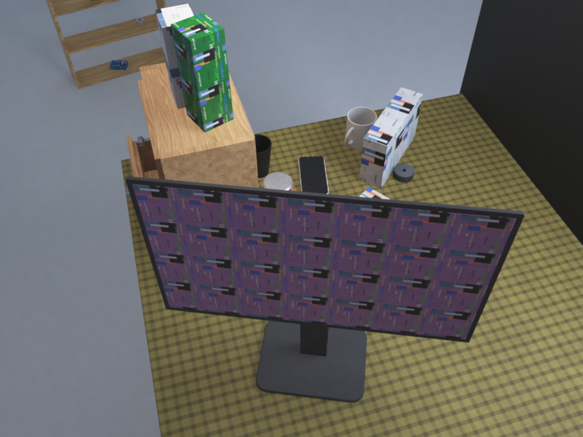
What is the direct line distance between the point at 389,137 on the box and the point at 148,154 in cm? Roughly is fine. 63 cm
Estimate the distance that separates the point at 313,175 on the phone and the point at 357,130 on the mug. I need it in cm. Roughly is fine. 18 cm
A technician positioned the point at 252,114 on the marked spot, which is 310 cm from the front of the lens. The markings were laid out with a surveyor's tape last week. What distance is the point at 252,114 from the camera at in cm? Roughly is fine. 310 cm
